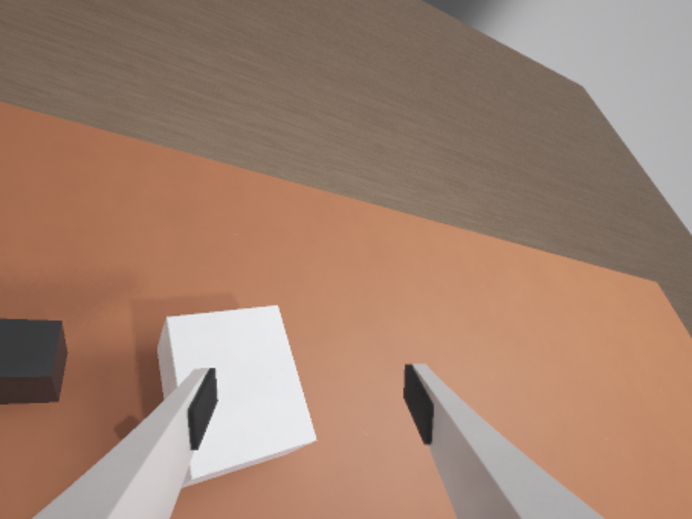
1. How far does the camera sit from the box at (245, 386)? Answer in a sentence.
The distance between the lens and the box at (245, 386) is 0.285 m.
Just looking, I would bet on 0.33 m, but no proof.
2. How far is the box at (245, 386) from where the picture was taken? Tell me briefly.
The scene depth at the box at (245, 386) is 0.285 m.
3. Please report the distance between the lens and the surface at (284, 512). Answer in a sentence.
The range from the camera to the surface at (284, 512) is 0.311 m.
